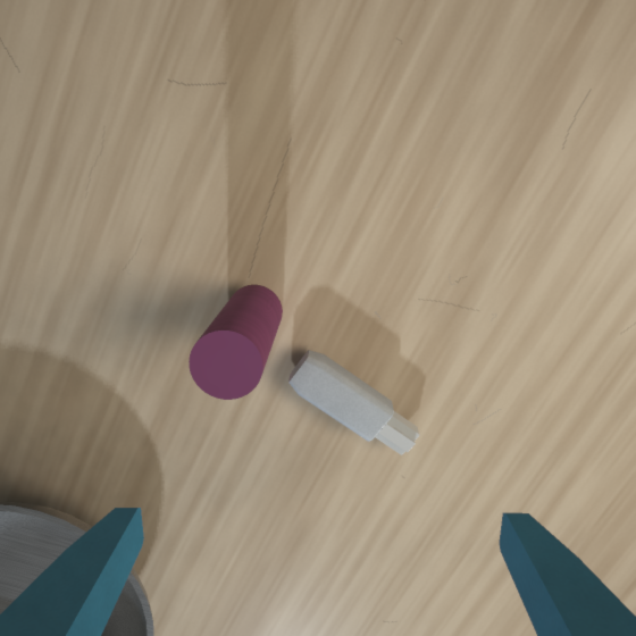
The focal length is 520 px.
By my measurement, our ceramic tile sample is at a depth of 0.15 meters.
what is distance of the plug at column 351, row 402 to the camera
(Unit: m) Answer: 0.202 meters.
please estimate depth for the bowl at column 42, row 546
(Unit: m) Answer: 0.237 meters.
